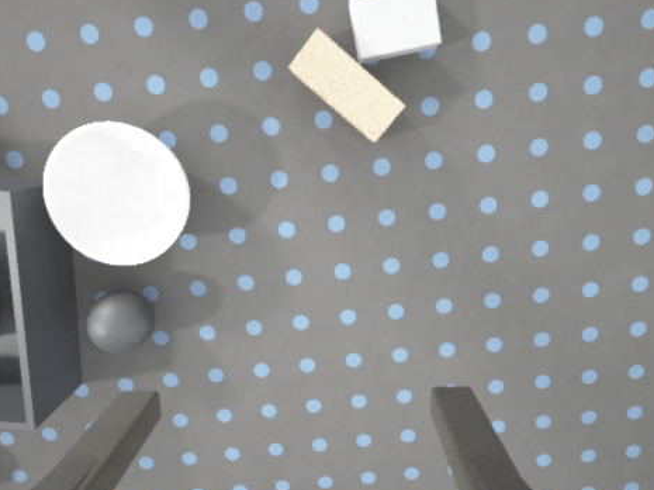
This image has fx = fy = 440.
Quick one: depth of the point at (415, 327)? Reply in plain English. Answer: About 35.7 cm.
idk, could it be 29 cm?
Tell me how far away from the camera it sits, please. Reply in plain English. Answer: 35.7 cm, roughly.
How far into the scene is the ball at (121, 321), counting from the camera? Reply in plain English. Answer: I'd say 31.5 cm.
